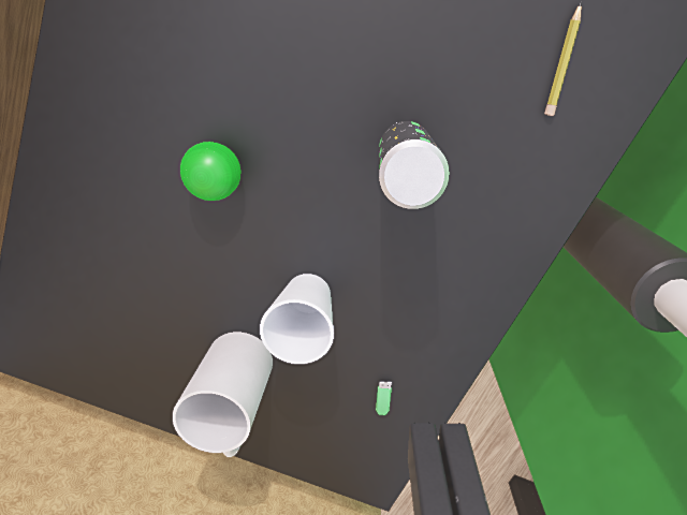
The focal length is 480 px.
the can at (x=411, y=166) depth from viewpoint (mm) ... 358
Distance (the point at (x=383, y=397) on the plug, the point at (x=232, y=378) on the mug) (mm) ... 193
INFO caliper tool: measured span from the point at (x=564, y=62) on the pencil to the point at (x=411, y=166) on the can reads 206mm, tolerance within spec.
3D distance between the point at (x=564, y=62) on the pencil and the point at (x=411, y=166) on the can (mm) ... 206
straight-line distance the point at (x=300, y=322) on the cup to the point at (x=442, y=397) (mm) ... 207
